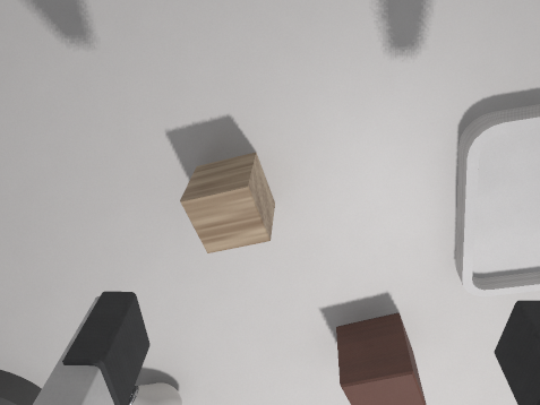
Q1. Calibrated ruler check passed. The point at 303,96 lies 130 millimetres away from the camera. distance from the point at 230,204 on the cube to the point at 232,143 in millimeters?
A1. Straight line: 25 millimetres.

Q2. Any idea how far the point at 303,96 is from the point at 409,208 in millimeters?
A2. 61 millimetres

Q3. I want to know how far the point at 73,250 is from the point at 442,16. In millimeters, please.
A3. It comes to 168 millimetres.

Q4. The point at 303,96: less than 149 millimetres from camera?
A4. Yes

